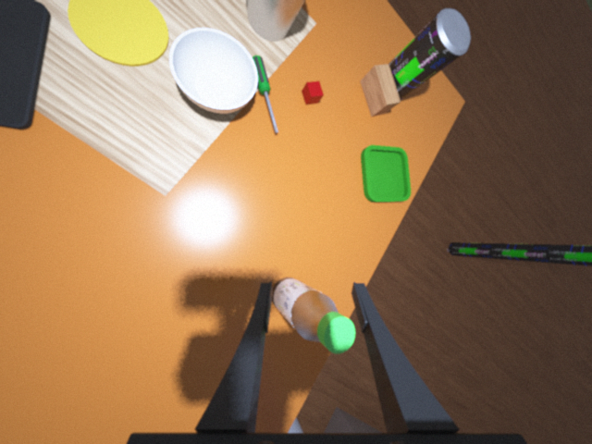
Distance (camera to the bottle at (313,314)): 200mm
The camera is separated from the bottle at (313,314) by 200mm.
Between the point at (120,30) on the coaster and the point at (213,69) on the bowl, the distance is 107mm.
